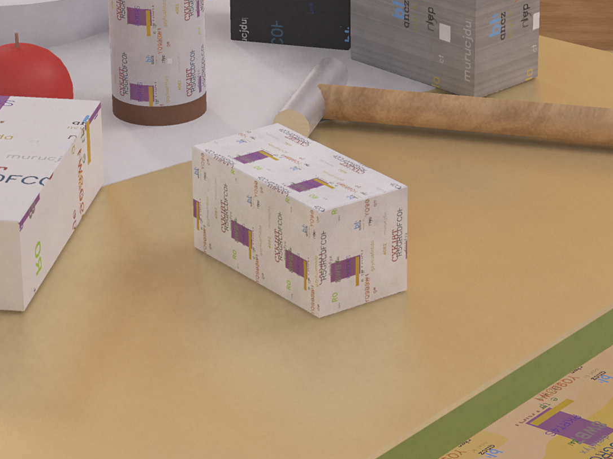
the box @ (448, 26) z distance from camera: 1.91 m
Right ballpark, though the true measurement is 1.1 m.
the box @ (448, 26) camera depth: 1.1 m
